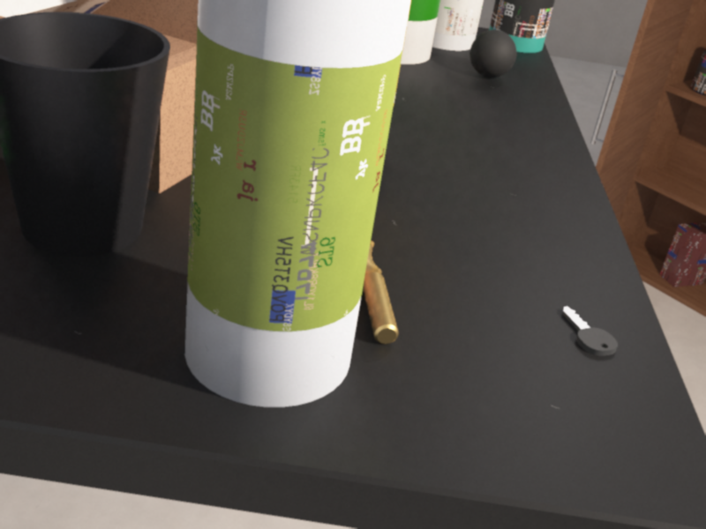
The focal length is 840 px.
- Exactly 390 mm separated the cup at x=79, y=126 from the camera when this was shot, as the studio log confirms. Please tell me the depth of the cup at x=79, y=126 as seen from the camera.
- 390 mm
